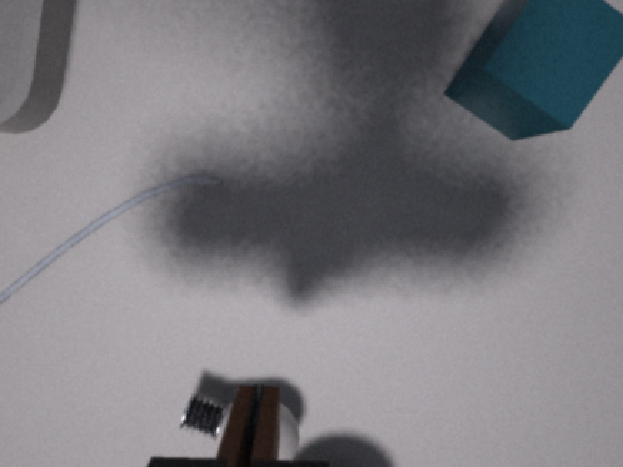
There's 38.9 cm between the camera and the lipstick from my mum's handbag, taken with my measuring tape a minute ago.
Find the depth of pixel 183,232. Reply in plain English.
I'd say 17.6 cm.
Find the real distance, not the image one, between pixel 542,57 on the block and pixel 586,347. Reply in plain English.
It's about 13.4 cm.
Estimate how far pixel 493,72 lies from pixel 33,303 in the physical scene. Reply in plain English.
Roughly 21.1 cm.
